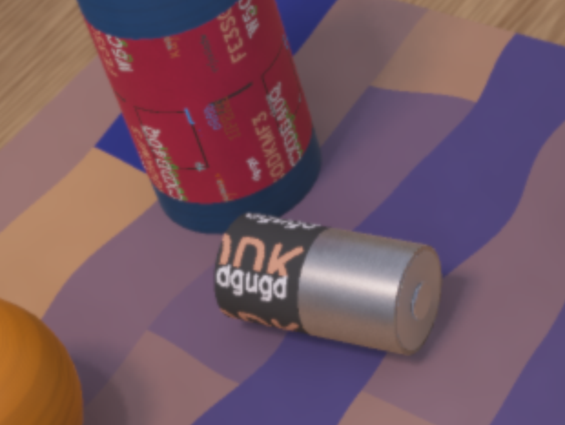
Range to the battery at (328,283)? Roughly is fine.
Around 52 cm.
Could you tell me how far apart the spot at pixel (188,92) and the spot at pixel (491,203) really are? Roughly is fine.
10 cm or so.
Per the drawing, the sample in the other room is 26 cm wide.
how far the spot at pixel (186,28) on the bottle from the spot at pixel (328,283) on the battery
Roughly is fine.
The distance is about 9 cm.
